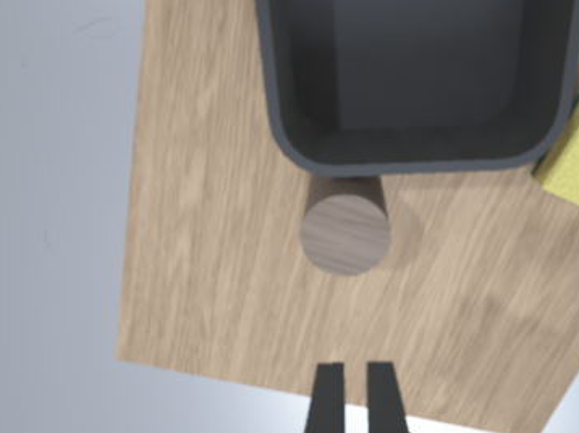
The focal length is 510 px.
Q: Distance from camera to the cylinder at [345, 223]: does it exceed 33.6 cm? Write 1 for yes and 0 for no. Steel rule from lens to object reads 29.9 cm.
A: 0
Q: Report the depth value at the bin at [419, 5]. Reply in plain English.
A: That's 32 cm.
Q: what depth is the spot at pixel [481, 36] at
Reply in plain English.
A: 32.3 cm.
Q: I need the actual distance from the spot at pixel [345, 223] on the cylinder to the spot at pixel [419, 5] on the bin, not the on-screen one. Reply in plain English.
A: 14.9 cm
